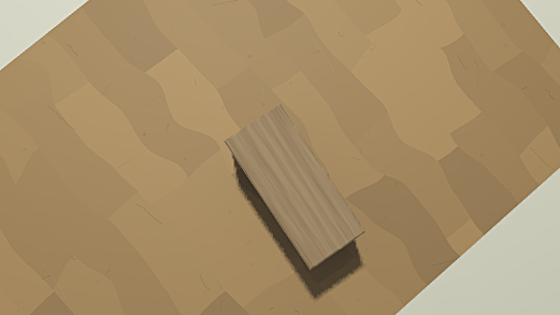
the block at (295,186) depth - 27.8 centimetres
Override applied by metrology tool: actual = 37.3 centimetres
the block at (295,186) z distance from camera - 37.3 centimetres
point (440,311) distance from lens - 45 centimetres
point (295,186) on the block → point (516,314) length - 24.6 centimetres
